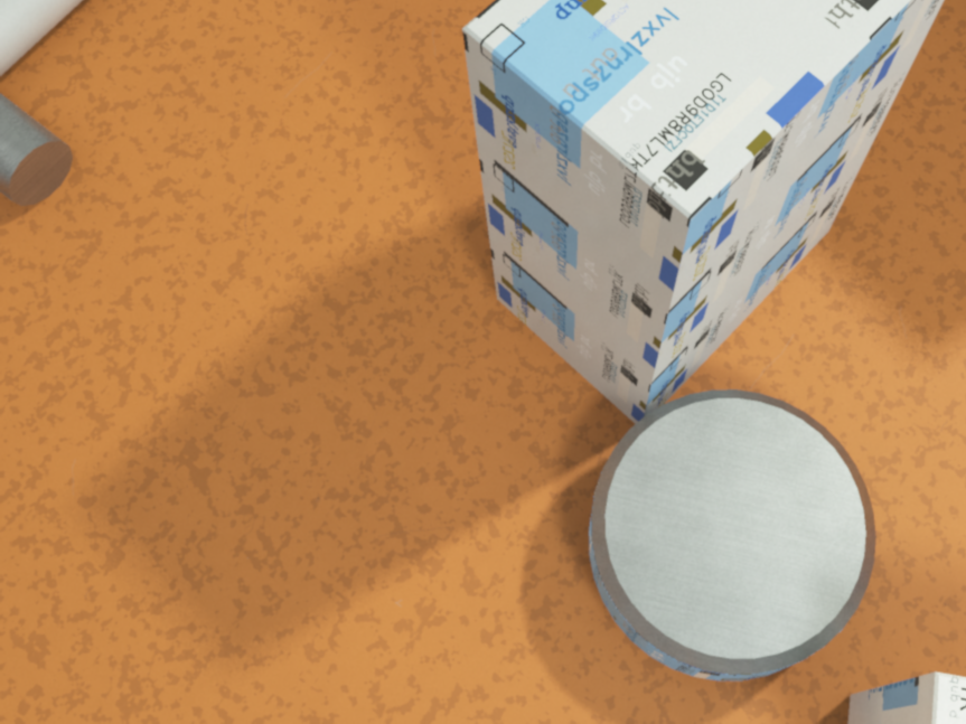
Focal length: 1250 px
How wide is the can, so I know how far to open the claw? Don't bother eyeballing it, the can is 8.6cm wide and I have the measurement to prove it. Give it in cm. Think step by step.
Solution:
True size ≈ 8.6 cm (your figure)
Answer: 8.6 cm
